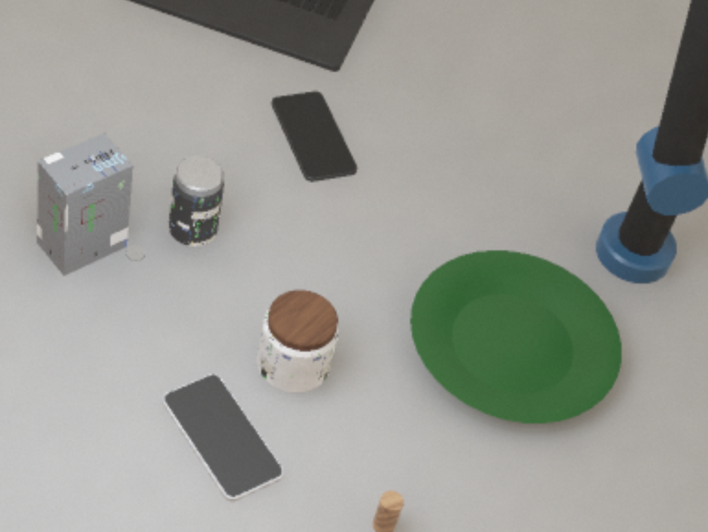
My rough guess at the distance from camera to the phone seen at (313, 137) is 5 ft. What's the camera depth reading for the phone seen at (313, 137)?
6.9 ft

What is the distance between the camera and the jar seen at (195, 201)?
6.2 ft

